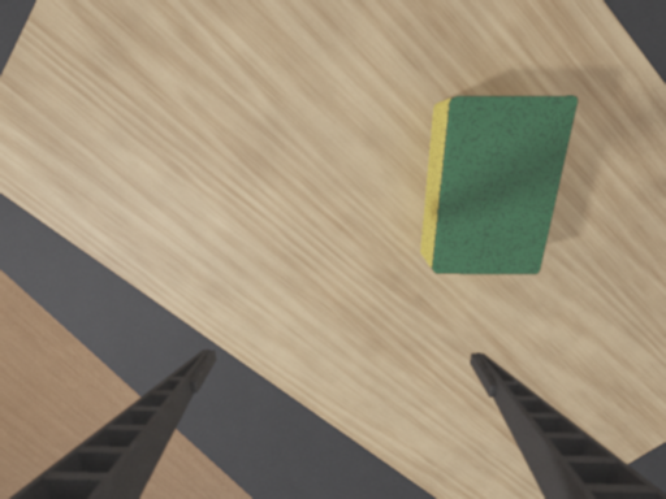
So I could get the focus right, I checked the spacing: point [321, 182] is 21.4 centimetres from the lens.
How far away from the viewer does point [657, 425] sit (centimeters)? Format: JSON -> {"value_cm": 27.3}
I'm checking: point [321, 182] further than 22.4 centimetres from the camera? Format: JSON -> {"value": false}
